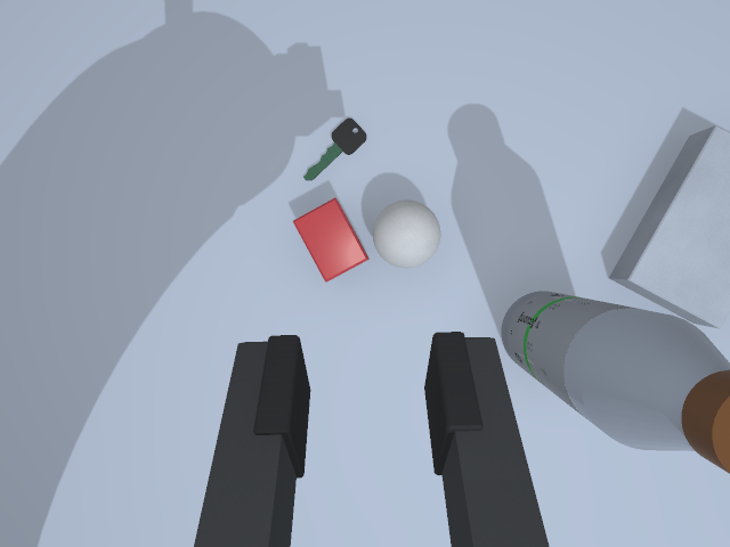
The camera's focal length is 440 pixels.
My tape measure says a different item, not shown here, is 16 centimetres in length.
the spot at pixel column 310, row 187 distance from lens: 30.3 centimetres
